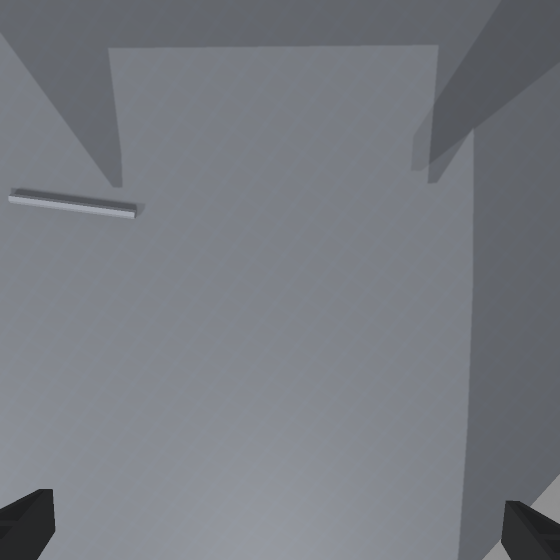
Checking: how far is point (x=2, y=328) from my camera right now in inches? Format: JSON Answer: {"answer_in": 7.6}
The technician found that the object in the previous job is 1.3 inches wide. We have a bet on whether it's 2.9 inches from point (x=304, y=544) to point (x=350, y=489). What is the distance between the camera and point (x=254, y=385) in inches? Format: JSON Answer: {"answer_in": 7.9}
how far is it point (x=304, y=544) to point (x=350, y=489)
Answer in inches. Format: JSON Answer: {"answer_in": 1.3}
